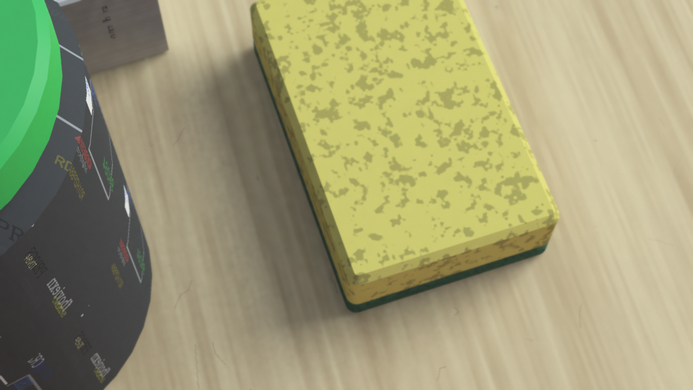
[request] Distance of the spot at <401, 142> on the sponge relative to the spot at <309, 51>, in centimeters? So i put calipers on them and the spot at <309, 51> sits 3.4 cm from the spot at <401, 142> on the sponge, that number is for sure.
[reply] 3.4 cm
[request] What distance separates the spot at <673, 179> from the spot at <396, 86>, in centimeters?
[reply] around 7.7 cm
